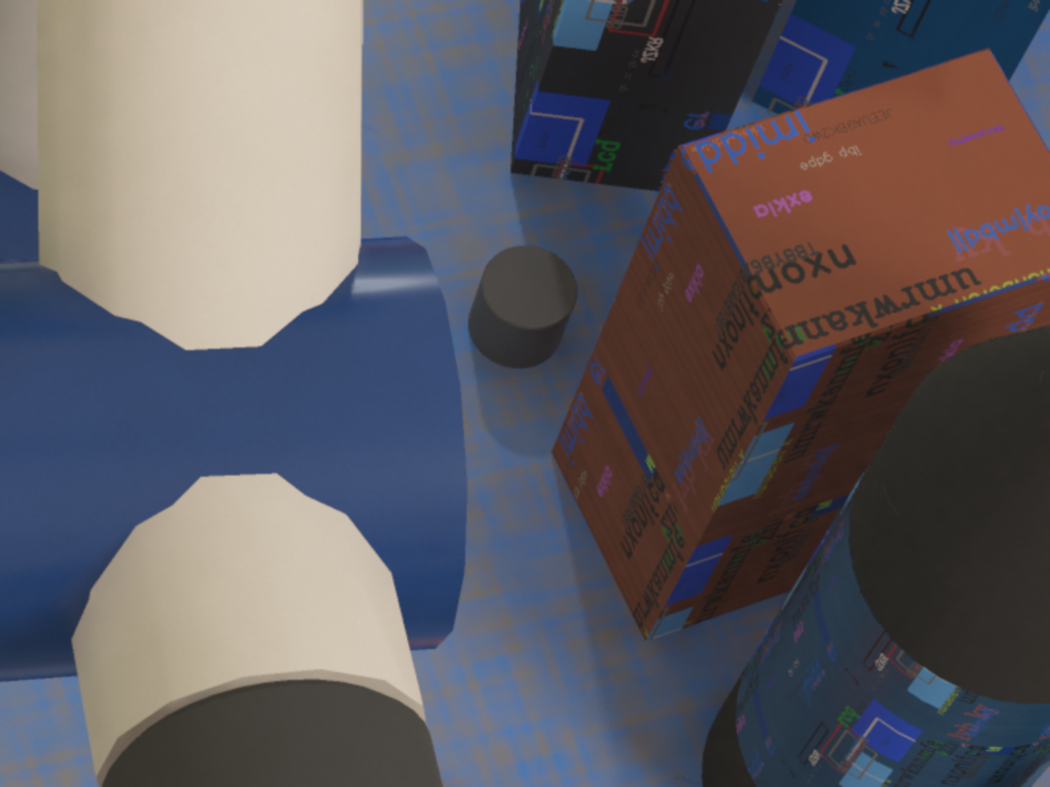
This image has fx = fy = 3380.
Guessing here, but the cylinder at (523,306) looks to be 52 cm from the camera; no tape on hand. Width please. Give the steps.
Depth ≈ 94.8 cm
Edge pixels: (477, 290), (567, 324)
Apparent span = √((567 - 477)² + (324 - 290)²) = 96 px
True span = depth × apparent span / focal length = 94.8 × 96 / 3380 = 2.7 cm
